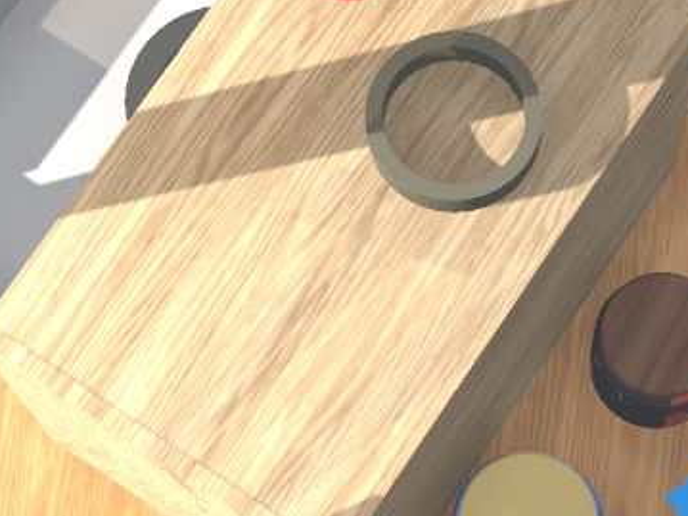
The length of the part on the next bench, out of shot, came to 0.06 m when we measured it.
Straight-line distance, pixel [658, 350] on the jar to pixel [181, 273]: 0.33 m.
